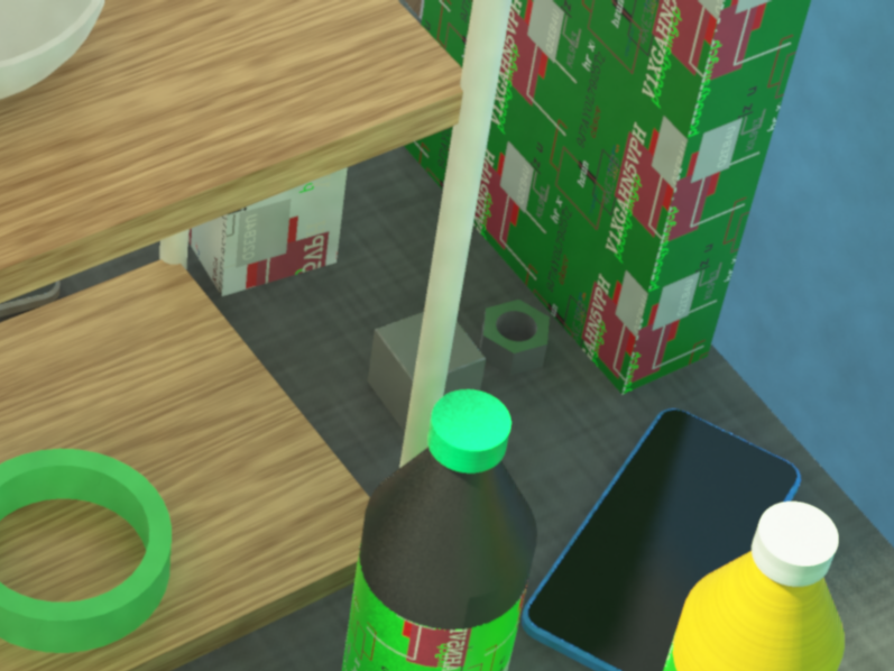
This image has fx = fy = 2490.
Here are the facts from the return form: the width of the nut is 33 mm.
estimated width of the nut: 33 mm
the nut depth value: 1258 mm
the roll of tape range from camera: 1070 mm
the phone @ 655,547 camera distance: 1175 mm
